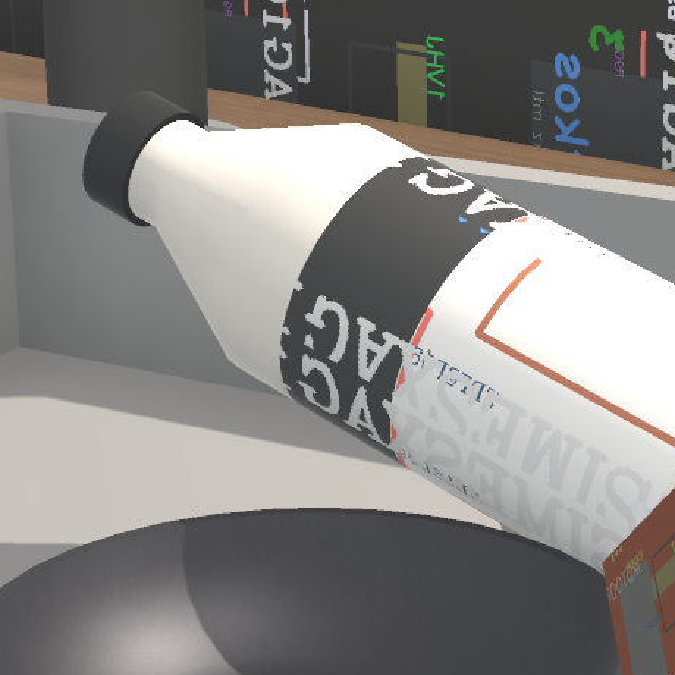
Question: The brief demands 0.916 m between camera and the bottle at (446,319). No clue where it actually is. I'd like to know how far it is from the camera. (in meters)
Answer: 0.629

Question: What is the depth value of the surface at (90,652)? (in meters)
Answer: 0.625

